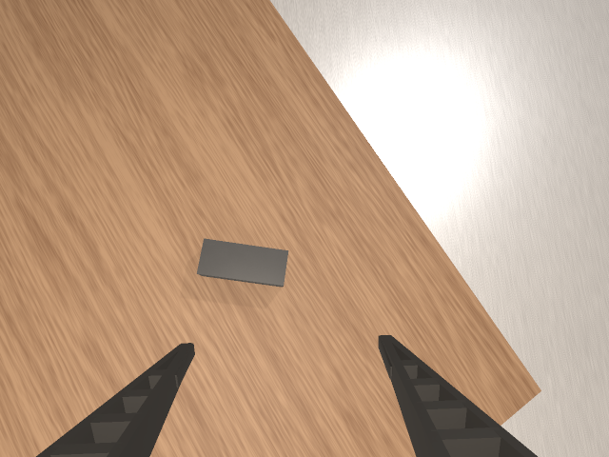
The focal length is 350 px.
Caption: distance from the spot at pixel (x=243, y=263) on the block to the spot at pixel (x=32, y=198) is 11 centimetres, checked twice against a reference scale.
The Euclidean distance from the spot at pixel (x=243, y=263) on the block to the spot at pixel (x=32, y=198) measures 11 centimetres.
